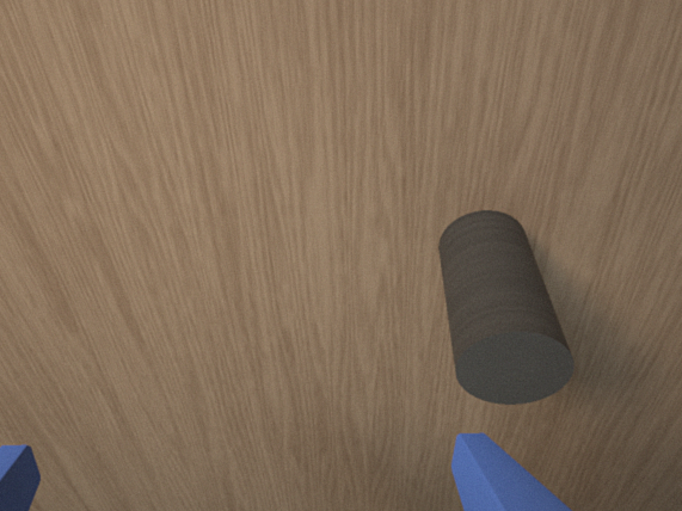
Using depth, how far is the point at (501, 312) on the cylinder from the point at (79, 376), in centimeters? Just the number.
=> 23.8
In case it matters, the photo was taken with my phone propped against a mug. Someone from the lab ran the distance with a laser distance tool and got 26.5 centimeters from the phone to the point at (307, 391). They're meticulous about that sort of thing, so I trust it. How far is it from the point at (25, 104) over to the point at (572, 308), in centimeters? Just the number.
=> 22.9
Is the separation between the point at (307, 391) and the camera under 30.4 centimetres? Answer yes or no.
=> yes
